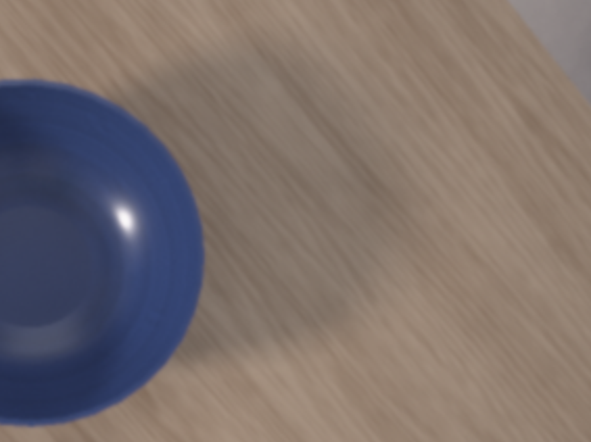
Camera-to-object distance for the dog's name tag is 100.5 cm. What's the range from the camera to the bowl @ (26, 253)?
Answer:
38.1 cm.
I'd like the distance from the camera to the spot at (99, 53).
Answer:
42.3 cm.
